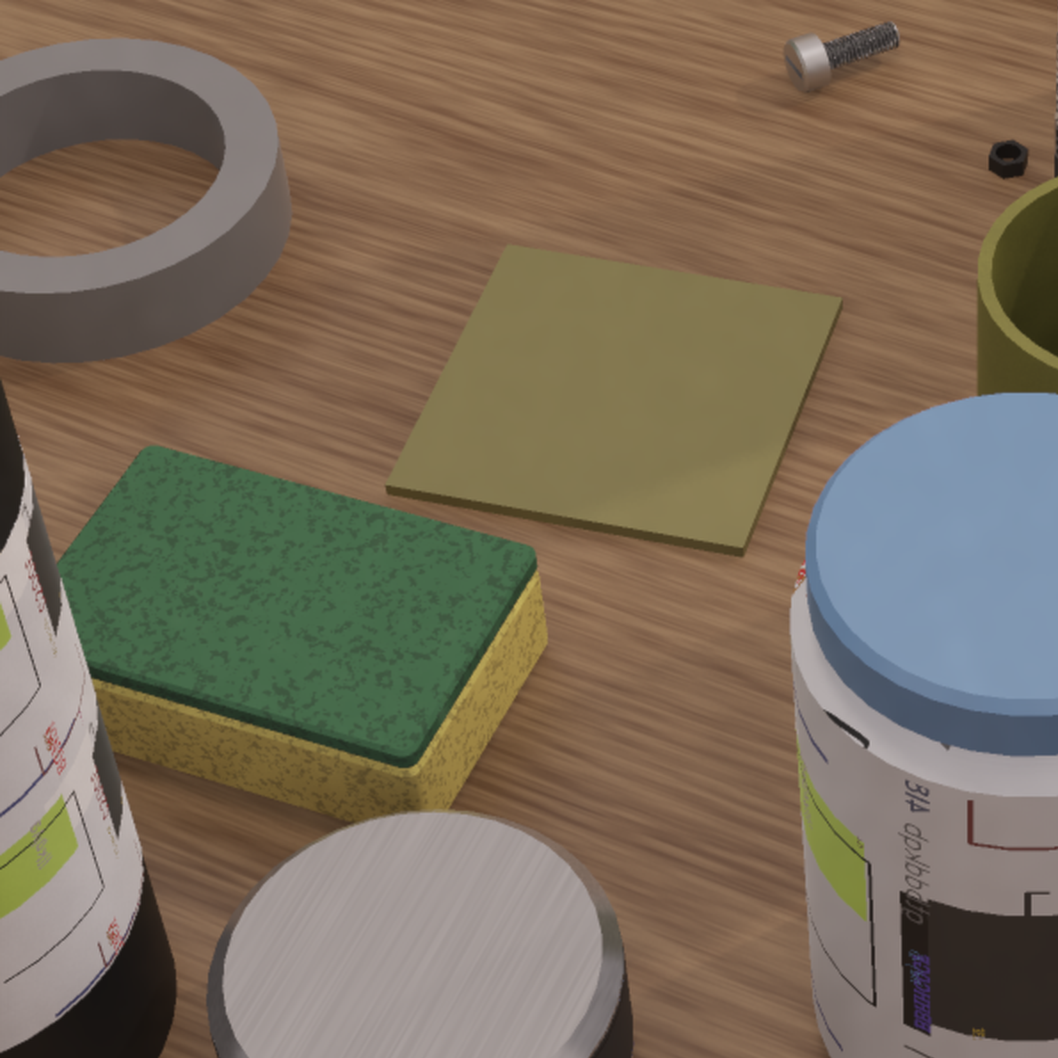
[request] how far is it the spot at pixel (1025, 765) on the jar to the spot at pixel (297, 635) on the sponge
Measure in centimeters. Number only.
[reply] 21.8
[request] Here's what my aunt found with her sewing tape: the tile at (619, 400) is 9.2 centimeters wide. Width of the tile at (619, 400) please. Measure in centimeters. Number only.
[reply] 9.2
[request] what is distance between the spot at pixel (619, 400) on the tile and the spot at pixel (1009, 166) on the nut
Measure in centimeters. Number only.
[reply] 13.3
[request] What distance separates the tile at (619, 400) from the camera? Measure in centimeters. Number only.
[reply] 82.6
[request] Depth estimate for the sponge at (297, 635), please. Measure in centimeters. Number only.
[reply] 73.6
